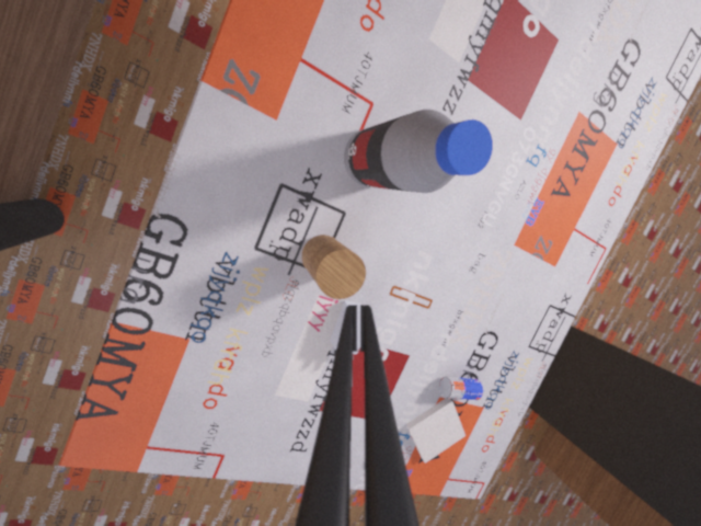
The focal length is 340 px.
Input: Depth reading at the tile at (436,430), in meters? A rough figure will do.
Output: 0.44 m
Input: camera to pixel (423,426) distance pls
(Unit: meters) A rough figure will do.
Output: 0.43 m
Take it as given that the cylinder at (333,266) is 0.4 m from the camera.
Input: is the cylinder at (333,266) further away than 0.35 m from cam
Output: yes
